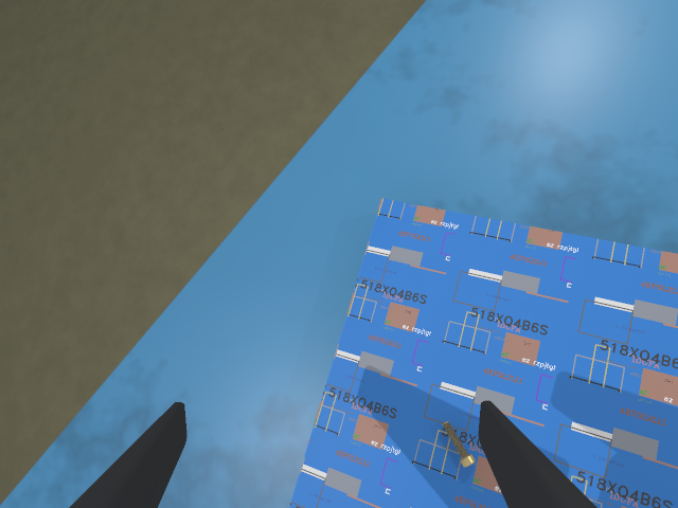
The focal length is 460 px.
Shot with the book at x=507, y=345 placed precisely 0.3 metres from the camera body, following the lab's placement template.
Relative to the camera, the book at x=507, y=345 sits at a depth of 0.3 metres.
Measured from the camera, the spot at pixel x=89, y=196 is 1.912 metres away.
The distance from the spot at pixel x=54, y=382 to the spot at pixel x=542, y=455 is 1.955 metres.
